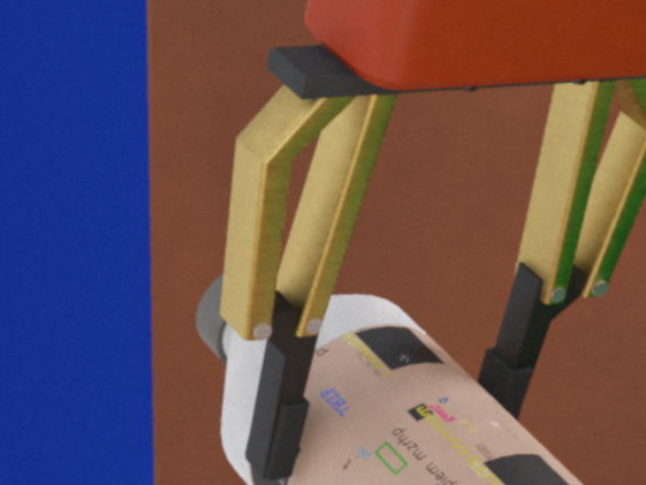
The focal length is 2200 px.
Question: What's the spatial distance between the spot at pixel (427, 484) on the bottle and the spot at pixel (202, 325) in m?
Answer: 0.123 m

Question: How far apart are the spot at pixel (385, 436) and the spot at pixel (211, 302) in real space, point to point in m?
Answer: 0.1 m

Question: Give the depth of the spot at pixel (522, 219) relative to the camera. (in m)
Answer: 0.806 m

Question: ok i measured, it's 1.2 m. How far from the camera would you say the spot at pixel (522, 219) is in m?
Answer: 1.2 m

